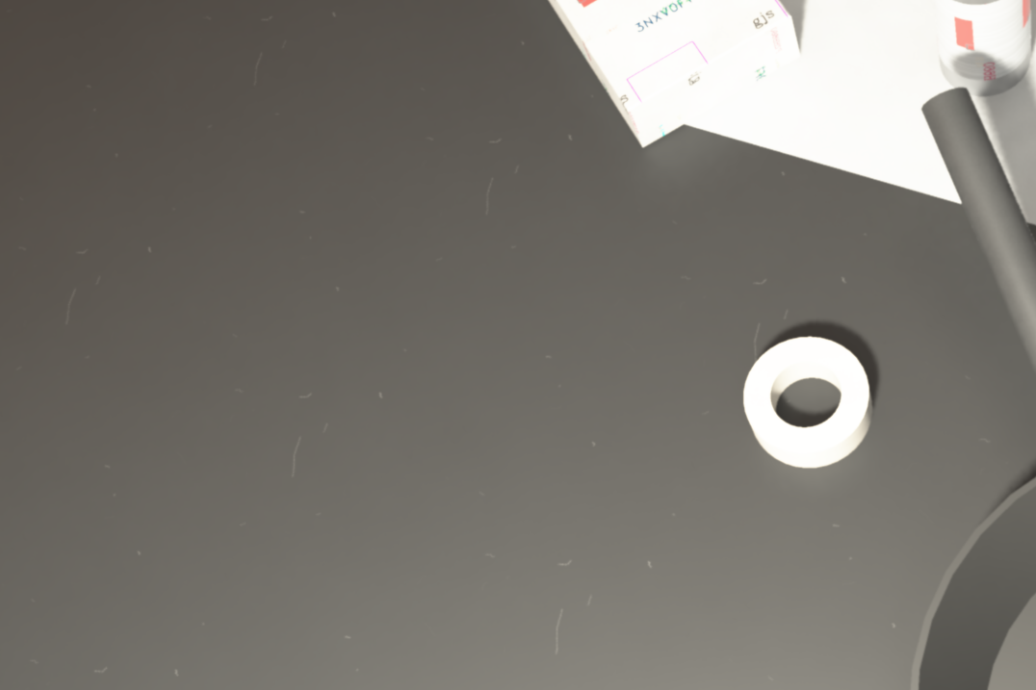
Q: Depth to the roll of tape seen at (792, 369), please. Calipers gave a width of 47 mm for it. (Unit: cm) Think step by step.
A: Real size: about 4.7 cm (your figure)
Edge pixels: (751, 425), (865, 379)
Size in the image = sqrt((865 - 751)^2 + (425 - 379)^2) = 123 px
Focal length: about 1840 px
Depth = focal length * real size / size in the image = 1840 * 4.7 / 123 = 70.3 cm
